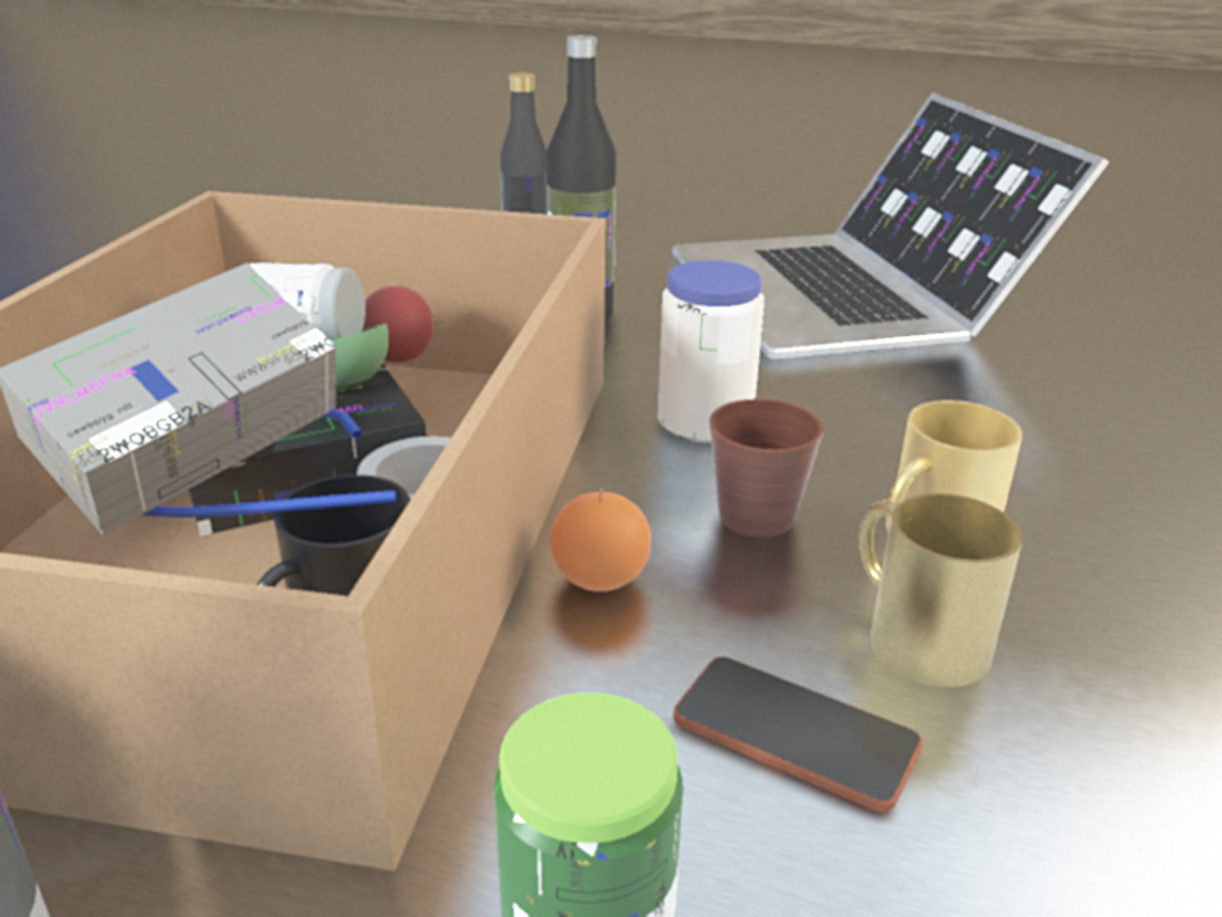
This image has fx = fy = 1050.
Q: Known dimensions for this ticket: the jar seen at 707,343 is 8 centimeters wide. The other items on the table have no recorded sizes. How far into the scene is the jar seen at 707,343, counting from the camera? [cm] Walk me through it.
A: Physical span ≈ 8.0 cm (from the question)
Edges: (662, 347), (758, 354)
Span in the image = √((758 - 662)² + (354 - 347)²) = 96 px
Distance from the camera = focal length · physical span / span in the image = 1050 · 8.0 / 96 = 87.5 cm
